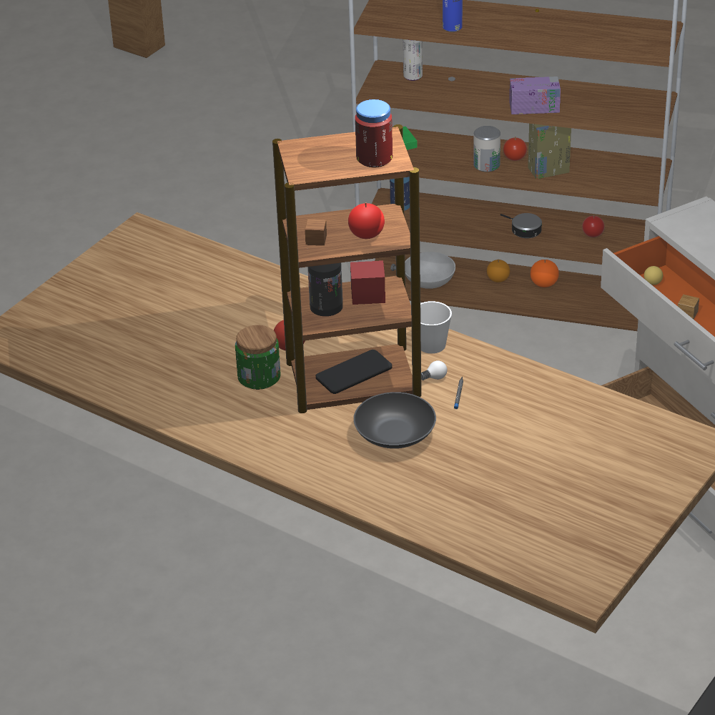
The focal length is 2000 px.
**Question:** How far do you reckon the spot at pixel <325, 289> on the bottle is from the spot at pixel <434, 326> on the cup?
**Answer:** approximately 0.29 meters

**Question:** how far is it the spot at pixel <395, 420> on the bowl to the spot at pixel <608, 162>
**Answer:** approximately 1.87 meters

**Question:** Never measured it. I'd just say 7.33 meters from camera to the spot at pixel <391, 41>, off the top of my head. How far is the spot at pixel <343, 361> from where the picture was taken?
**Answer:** approximately 4.09 meters

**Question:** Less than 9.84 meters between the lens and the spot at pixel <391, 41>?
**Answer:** yes

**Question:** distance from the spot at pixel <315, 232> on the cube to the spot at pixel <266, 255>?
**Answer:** approximately 2.25 meters

